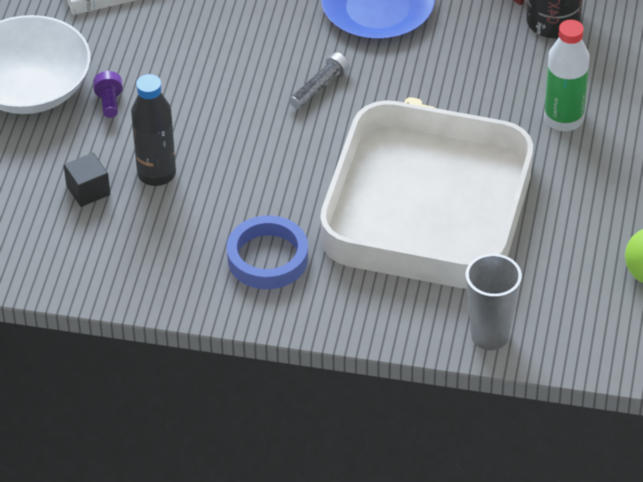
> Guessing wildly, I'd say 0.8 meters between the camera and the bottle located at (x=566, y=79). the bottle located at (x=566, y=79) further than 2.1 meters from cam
Yes
